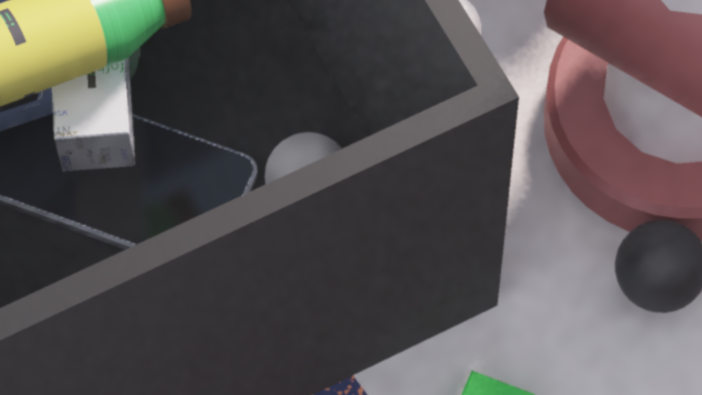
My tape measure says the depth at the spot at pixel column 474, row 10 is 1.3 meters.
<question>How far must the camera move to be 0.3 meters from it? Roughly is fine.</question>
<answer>1 meter</answer>
